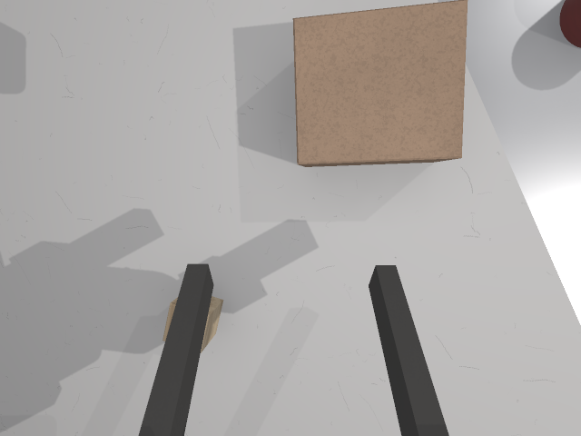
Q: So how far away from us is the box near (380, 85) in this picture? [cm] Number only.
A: 13.8
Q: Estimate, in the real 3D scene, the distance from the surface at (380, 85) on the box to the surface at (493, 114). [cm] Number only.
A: 7.8
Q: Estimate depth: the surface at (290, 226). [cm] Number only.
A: 19.4
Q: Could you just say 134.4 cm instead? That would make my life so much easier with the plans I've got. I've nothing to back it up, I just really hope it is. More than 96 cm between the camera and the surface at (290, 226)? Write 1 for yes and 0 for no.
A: 0
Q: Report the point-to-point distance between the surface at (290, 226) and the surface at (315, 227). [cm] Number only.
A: 1.6
